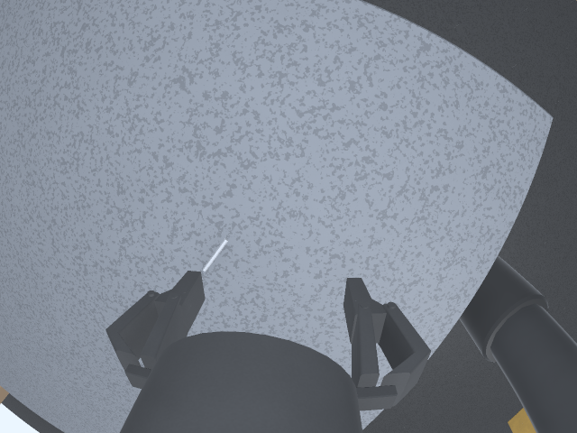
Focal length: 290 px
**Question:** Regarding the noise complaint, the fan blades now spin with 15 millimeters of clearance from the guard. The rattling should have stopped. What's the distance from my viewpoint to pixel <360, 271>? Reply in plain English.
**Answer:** About 213 millimeters.

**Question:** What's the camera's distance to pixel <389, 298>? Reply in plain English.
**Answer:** 220 millimeters from the camera.

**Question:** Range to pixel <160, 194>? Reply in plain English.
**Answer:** Close to 199 millimeters.

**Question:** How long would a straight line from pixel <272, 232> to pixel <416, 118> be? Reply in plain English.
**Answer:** About 128 millimeters apart.

